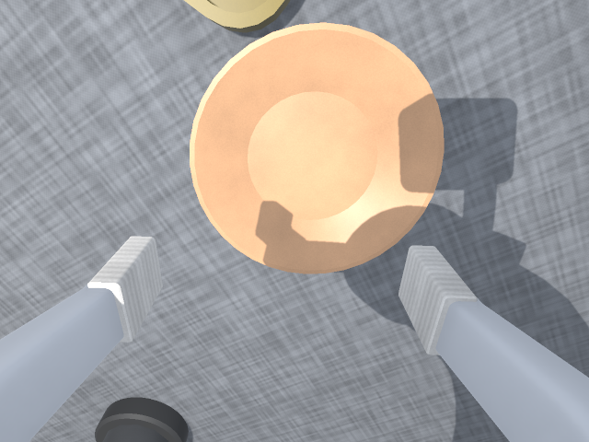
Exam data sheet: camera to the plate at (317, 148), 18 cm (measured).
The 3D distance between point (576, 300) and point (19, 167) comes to 37 cm.
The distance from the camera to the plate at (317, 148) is 18 cm.
